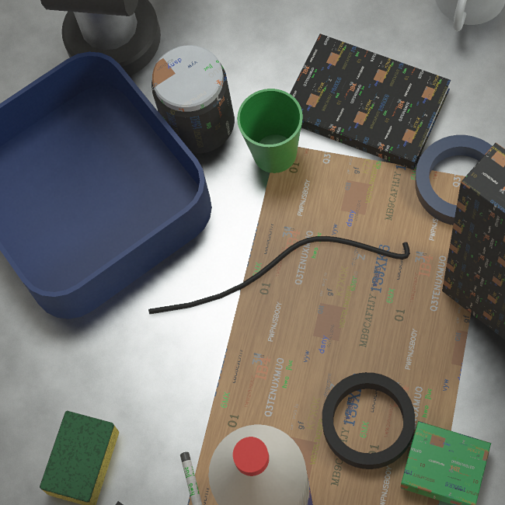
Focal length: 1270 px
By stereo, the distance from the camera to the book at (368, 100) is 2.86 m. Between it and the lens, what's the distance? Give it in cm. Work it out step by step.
Depth = 286.0 cm (from the question)
Answer: 286.0 cm
